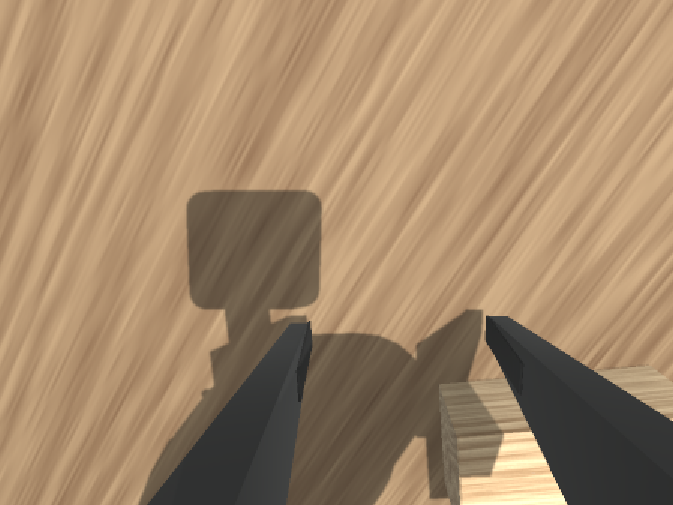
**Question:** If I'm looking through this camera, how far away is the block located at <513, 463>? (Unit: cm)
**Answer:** 12.9cm

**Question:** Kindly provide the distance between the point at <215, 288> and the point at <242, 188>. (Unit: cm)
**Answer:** 3.7cm

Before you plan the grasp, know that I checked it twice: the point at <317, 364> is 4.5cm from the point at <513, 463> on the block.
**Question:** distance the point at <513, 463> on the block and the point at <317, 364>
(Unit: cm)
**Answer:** 4.5cm

